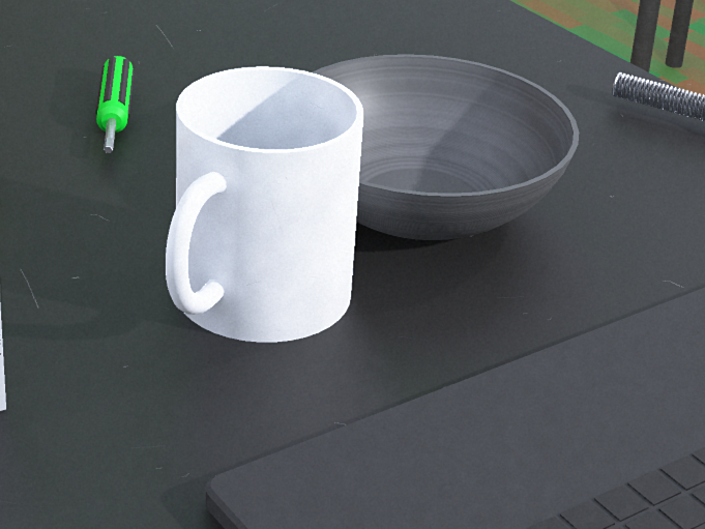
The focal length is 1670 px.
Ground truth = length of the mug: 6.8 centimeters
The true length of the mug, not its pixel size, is 6.8 centimeters.
